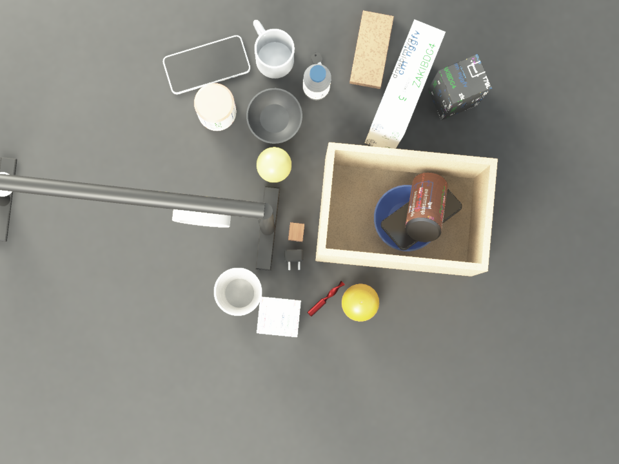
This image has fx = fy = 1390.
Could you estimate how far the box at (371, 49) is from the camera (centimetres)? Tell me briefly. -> Around 267 centimetres.
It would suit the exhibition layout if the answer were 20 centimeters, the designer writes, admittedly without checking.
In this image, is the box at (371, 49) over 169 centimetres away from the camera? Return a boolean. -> true
